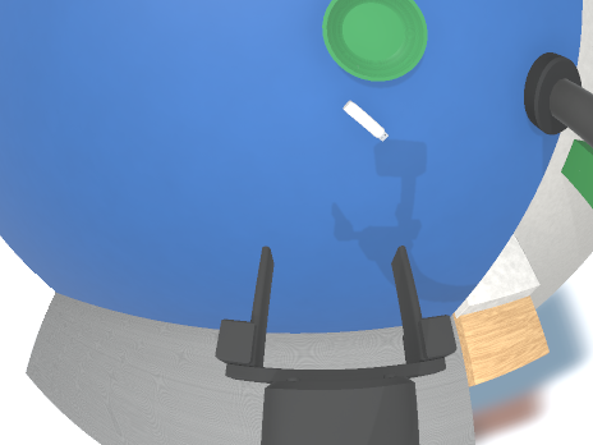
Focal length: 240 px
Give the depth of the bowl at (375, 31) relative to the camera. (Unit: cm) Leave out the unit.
12.8
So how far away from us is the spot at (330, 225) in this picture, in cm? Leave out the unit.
28.2
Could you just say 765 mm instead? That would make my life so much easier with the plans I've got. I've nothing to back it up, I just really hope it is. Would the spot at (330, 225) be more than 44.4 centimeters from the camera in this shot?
no
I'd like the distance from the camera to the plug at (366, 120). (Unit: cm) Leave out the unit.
17.9
